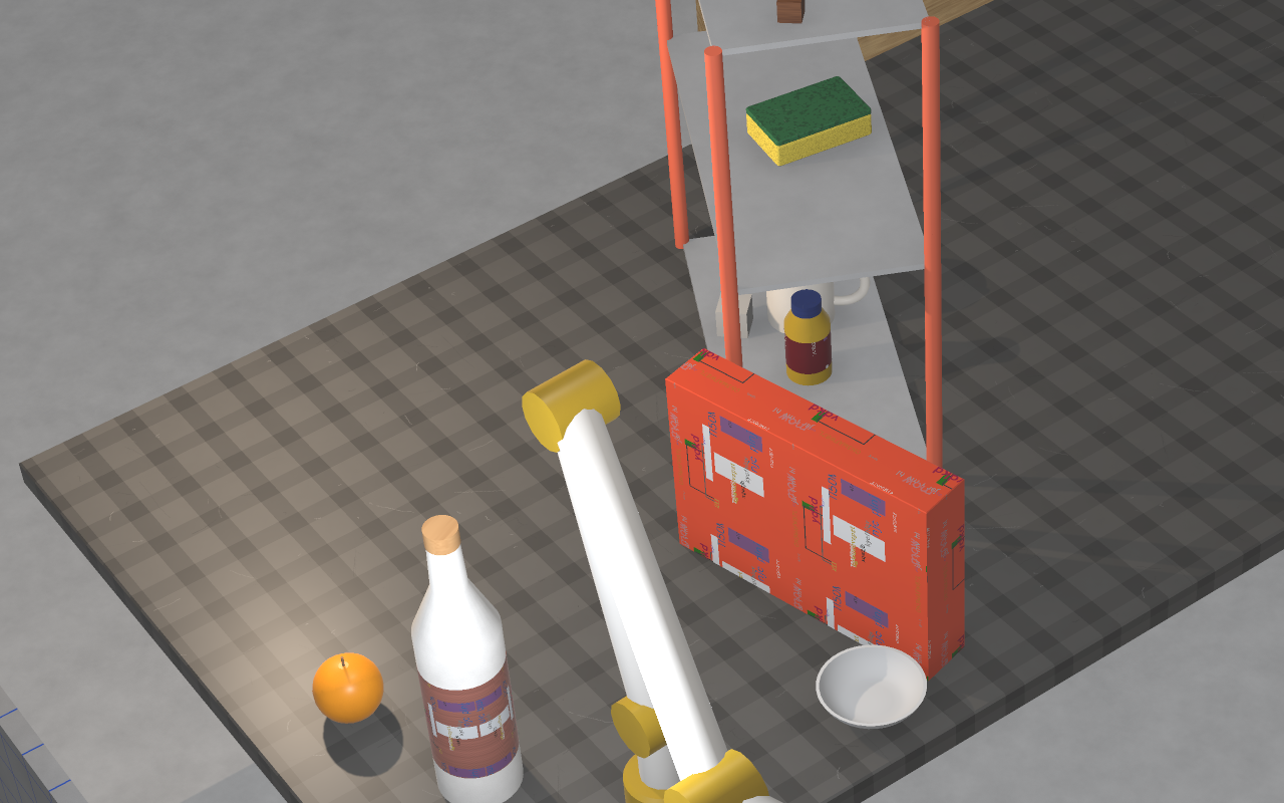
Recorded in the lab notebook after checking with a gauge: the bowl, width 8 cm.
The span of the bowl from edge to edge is 8 cm.
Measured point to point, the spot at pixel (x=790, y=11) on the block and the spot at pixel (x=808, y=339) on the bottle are 40 cm apart.
